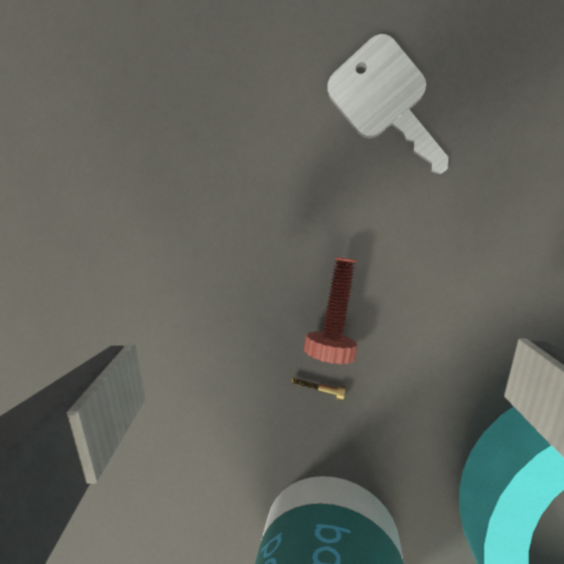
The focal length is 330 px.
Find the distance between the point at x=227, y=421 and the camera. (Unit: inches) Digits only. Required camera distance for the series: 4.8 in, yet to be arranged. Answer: 5.7
